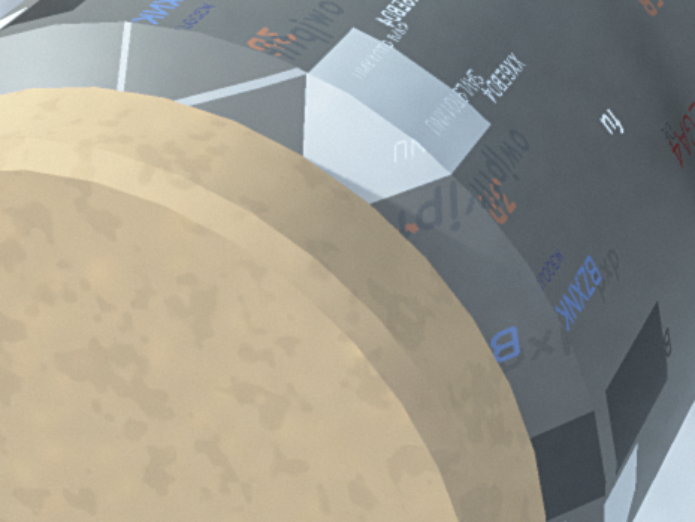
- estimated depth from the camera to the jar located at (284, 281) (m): 0.19
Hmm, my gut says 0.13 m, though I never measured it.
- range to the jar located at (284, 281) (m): 0.19
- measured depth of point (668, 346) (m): 0.23
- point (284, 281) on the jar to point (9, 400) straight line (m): 0.03
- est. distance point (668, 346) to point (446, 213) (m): 0.04
